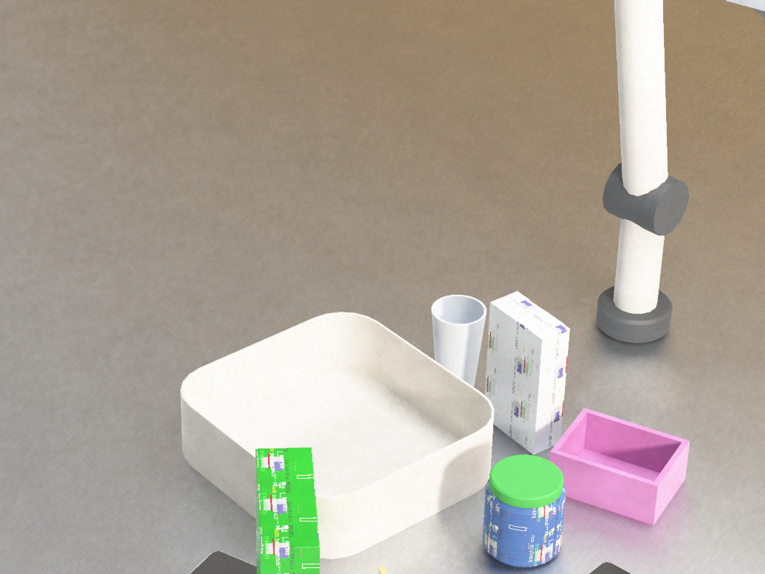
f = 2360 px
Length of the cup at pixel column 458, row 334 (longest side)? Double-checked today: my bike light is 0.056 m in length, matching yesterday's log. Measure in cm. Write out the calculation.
Depth ≈ 290.4 cm
Edge pixels: (448, 370), (461, 294)
Size in pixels = √((461 - 448)² + (370 - 294)²) = 77 px
True size = depth · size in pixels / focal length = 290.4 · 77 / 2360 = 9.5 cm
